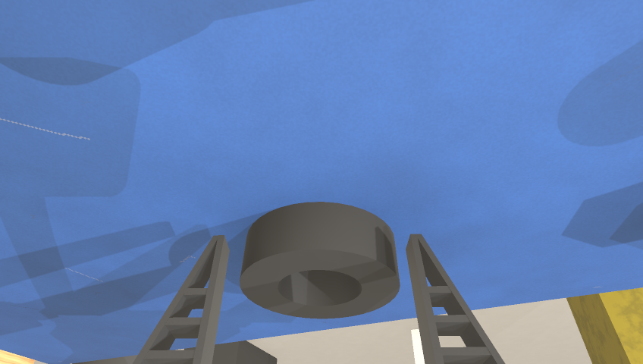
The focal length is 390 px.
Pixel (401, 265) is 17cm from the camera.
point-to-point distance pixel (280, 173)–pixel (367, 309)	7.2cm
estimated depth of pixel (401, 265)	17cm
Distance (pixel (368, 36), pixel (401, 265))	11cm
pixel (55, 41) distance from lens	9cm
